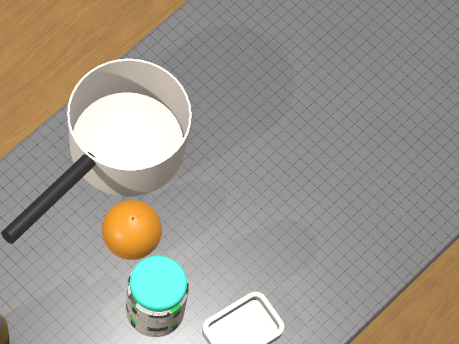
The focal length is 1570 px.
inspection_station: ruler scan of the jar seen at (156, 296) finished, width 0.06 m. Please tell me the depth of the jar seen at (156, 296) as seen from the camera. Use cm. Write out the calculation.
Actual size ≈ 6.0 cm (your figure)
Edges: (127, 291), (186, 301)
Size in the image = √((186 − 127)² + (301 − 291)²) = 60 px
Depth = focal length × actual size / size in the image = 1570 × 6.0 / 60 = 157.0 cm
